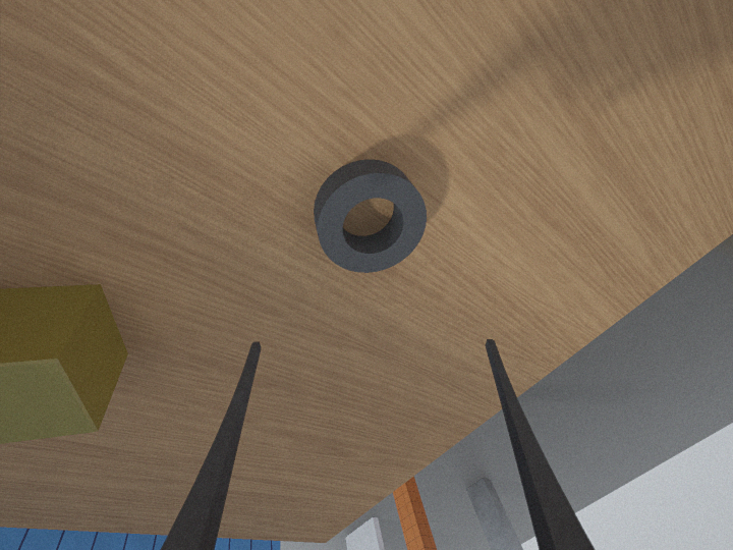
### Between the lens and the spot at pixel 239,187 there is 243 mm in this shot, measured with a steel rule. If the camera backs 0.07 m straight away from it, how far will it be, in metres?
0.313

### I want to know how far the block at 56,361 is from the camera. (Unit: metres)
0.206

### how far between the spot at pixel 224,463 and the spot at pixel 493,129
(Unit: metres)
0.253

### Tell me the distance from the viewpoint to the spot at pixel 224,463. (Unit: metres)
0.137

